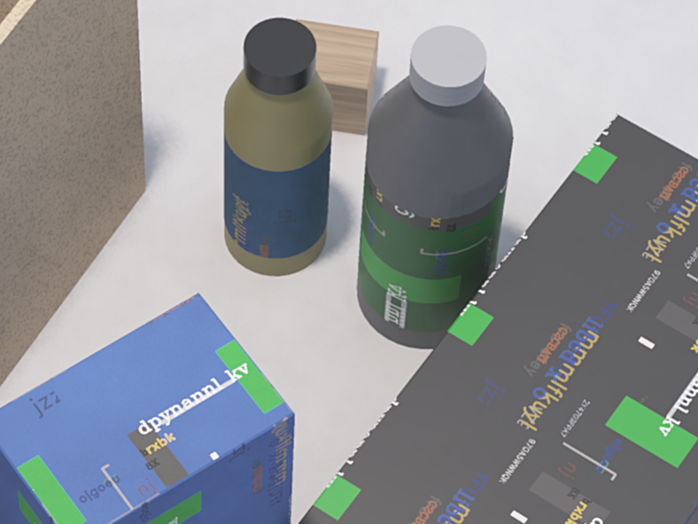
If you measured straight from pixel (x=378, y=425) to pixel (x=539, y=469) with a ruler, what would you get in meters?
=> 0.066 m.
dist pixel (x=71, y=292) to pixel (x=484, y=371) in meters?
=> 0.214 m.
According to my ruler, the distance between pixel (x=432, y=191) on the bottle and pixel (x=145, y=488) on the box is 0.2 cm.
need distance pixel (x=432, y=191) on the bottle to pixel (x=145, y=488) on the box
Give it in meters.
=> Roughly 0.196 m. The 0.2 cm figure must have the wrong number or unit.
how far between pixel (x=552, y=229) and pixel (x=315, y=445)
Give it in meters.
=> 0.141 m.
